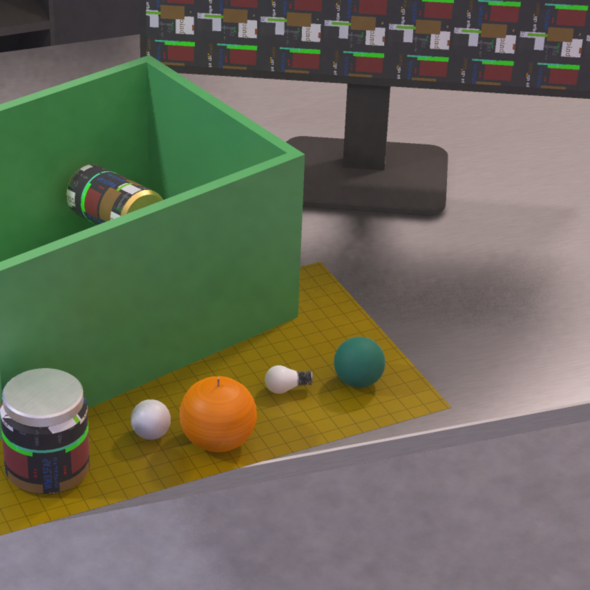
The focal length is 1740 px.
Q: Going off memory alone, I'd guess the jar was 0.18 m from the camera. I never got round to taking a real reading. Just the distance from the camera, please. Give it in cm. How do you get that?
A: True size: about 12.8 cm
Opposite edges: (41, 368), (47, 493)
Size in the image = sqrt((47 - 41)^2 + (493 - 368)^2) = 125 px
Depth = focal length * true size / size in the image = 1740 * 12.8 / 125 = 178.2 cm
